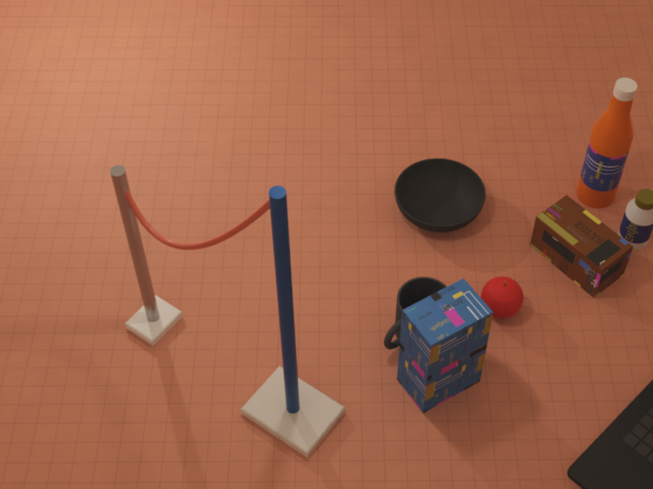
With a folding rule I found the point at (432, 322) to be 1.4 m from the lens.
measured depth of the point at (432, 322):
1.4 m.
